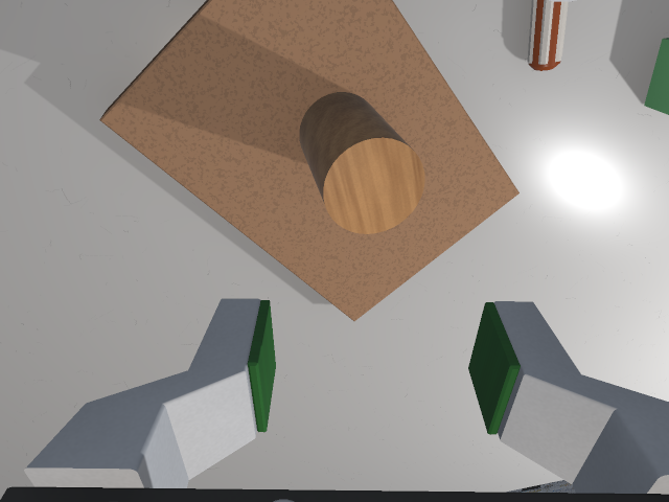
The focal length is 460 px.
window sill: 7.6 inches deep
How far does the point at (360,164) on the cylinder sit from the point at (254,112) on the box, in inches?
3.3 inches.
